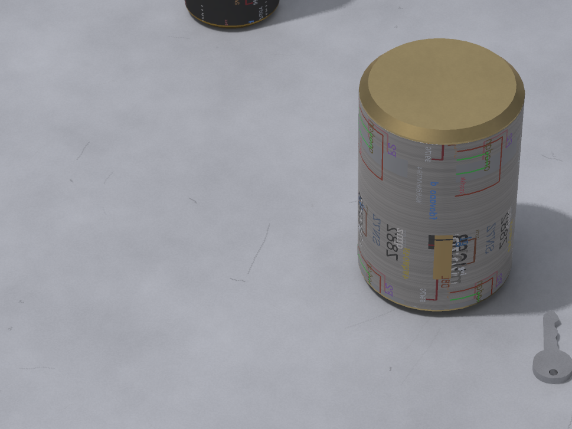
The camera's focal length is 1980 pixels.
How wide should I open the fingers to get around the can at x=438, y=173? 7.2 cm
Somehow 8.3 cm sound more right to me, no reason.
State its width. 7.2 cm
